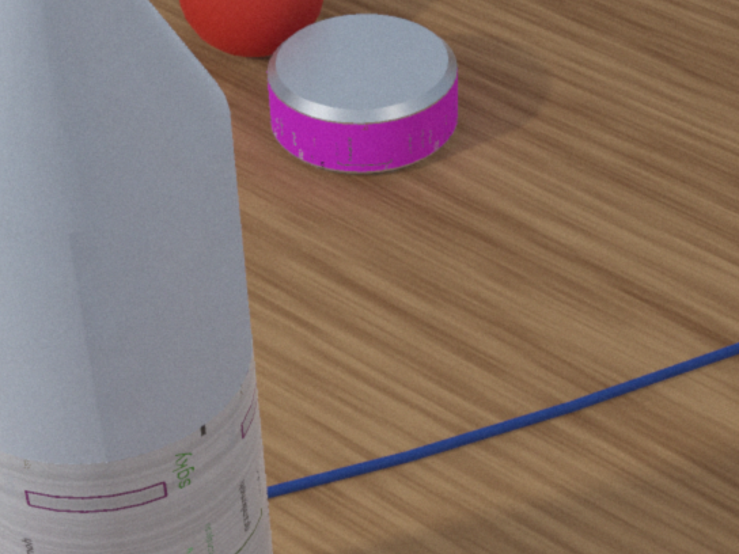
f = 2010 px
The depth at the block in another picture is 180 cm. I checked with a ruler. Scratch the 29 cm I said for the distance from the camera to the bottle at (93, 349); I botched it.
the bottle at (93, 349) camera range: 51.4 cm
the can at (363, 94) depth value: 88.2 cm
